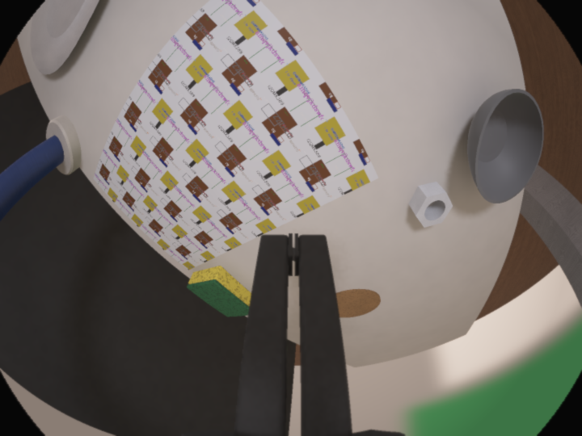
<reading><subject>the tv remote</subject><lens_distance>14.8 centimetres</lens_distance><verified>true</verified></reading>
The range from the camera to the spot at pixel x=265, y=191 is 19.1 centimetres.
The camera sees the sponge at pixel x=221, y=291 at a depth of 26.1 centimetres.
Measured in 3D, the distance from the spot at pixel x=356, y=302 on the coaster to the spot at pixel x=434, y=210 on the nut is 20 centimetres.
